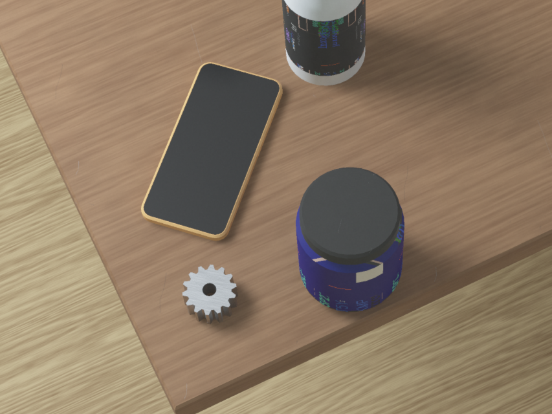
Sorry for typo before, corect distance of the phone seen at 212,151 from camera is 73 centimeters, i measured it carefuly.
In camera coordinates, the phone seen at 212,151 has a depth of 73 centimeters.
